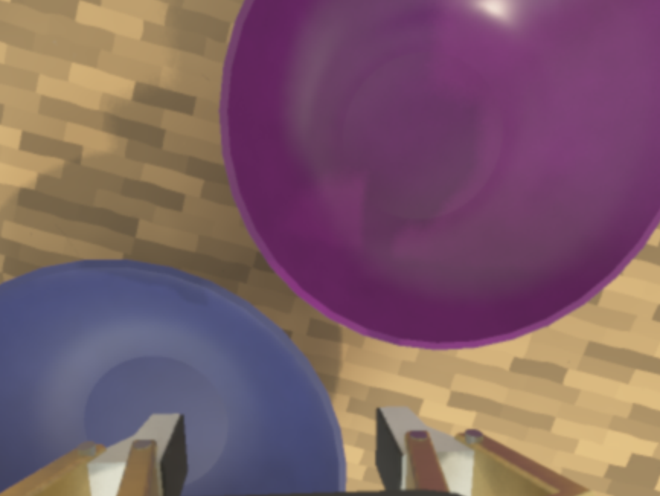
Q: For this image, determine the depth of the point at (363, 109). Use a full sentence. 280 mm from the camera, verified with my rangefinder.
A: The camera is separated from the point at (363, 109) by 280 mm.
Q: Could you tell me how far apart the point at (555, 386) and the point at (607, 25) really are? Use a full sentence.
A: From the point at (555, 386) to the point at (607, 25) it is 217 mm.
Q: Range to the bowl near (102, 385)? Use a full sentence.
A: Relative to the camera, the bowl near (102, 385) sits at a depth of 275 mm.
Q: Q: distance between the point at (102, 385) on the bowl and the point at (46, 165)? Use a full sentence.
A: Measured point to point, the point at (102, 385) on the bowl and the point at (46, 165) are 145 mm apart.
